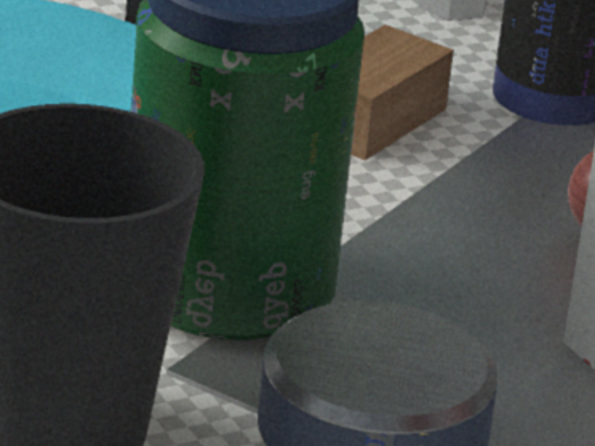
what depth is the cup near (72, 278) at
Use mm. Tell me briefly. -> Roughly 932 mm.
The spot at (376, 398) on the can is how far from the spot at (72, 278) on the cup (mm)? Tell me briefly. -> Roughly 120 mm in a straight line.
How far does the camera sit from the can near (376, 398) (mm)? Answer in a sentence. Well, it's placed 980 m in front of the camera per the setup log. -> That 980 m doesn't fit this picture. I'd estimate 978 mm.
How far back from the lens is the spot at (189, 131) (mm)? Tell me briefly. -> Estimated at 1023 mm.
